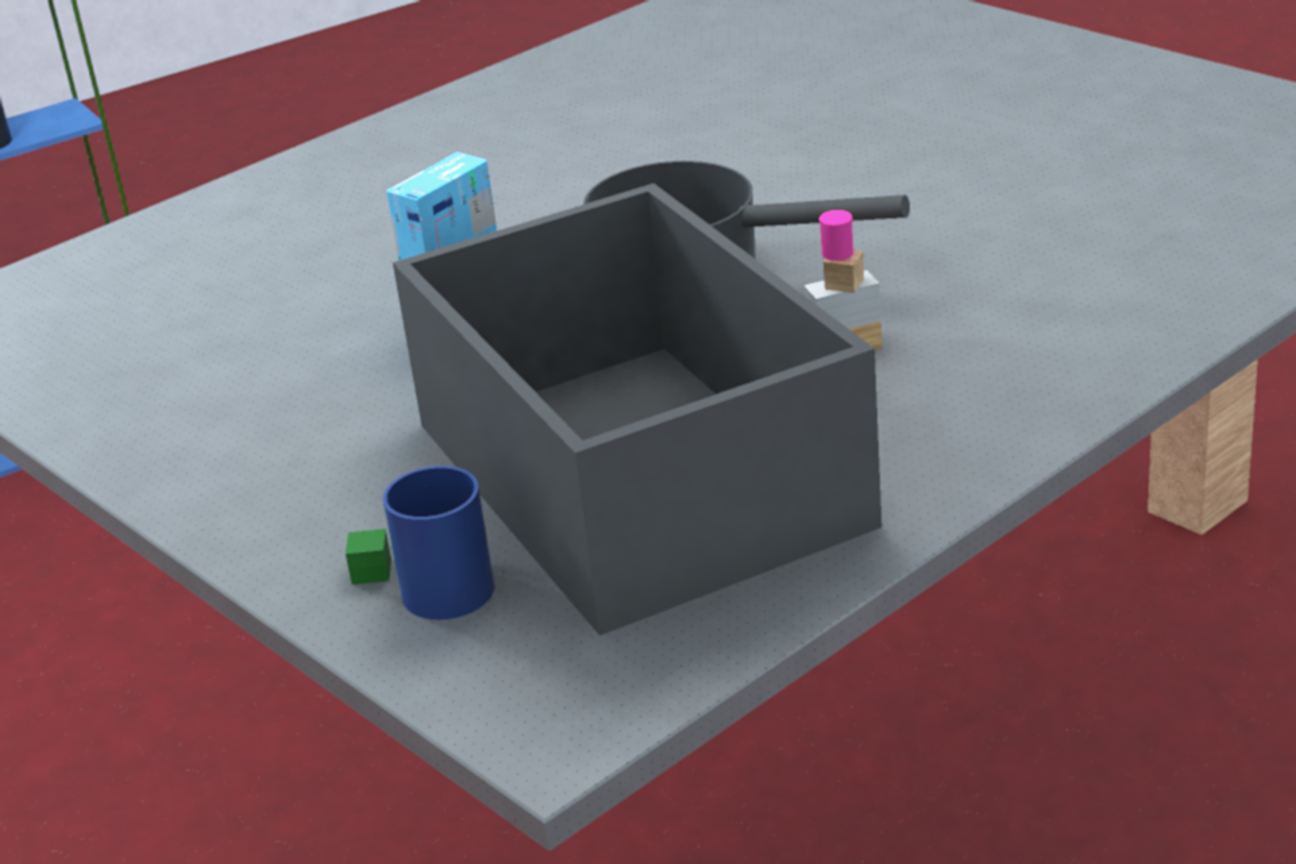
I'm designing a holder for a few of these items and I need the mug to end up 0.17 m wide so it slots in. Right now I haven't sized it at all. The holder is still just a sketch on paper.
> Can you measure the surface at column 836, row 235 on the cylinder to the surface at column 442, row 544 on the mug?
Roughly 0.51 m in a straight line.
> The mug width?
It measures about 0.07 m.
